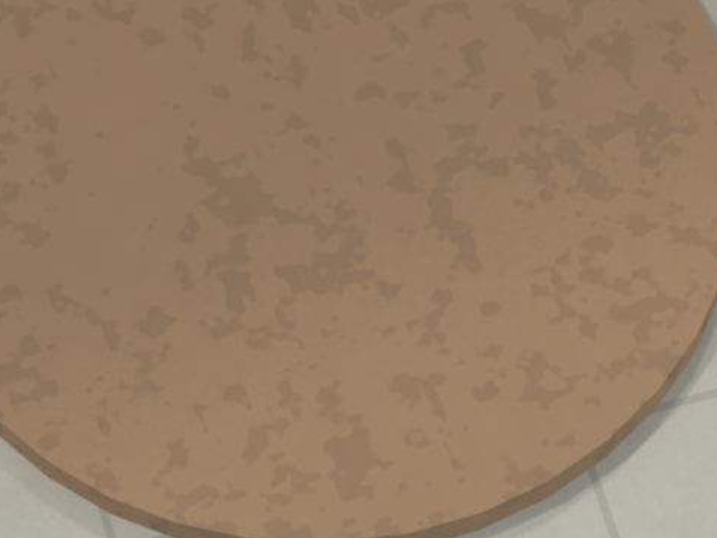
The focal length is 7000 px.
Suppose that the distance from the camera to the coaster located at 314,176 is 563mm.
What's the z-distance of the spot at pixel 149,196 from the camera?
562mm
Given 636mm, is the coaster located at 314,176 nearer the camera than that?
Yes
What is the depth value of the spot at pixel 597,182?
563mm
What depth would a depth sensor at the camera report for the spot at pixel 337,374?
555mm
